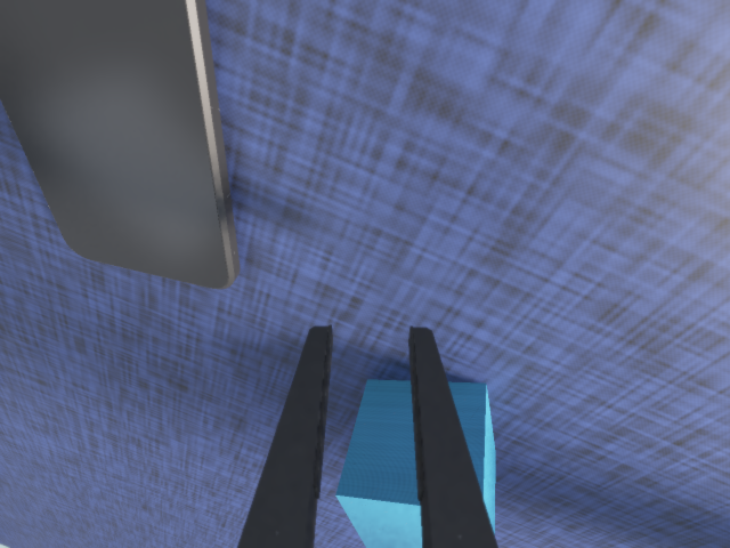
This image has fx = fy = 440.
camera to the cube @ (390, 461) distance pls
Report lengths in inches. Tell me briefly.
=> The cube @ (390, 461) sits 6.7in from the camera.
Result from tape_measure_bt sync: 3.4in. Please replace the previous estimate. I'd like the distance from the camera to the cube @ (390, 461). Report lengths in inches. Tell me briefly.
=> Relative to the camera, the cube @ (390, 461) sits at a depth of 3.4in.
